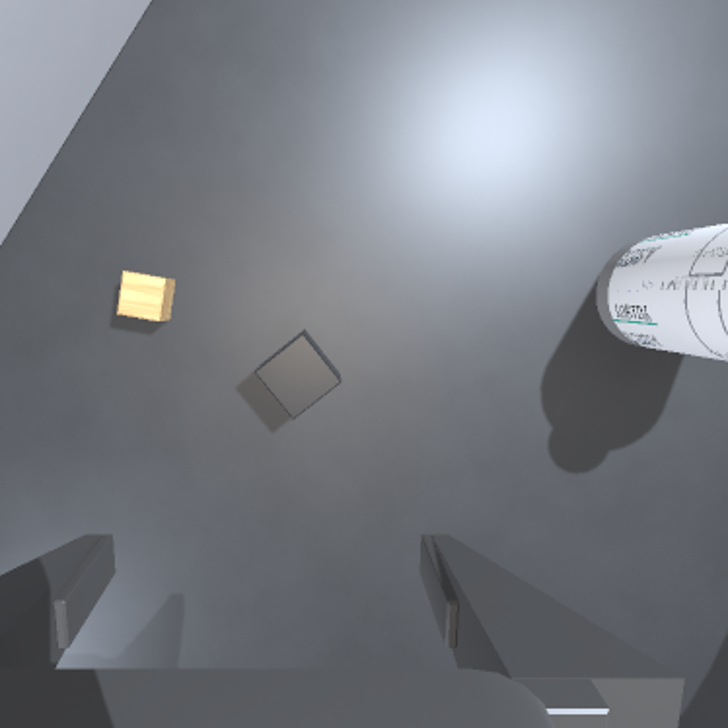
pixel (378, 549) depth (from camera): 377 mm
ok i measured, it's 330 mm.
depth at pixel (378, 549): 330 mm
